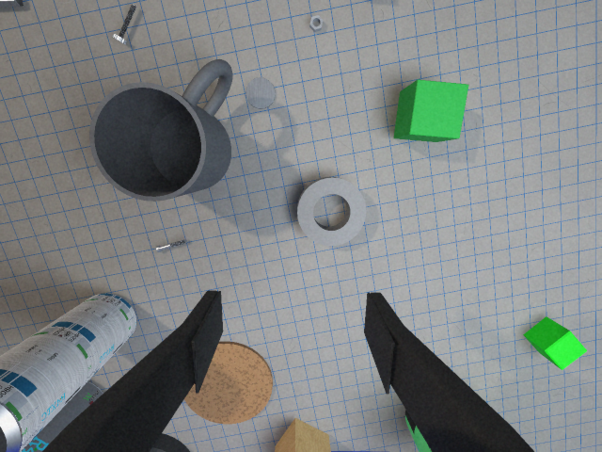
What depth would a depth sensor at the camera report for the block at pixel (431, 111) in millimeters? 225mm
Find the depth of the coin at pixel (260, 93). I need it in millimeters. 255mm
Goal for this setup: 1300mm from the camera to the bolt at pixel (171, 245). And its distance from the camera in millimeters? 276mm
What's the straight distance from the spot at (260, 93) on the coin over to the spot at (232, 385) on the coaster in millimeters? 281mm
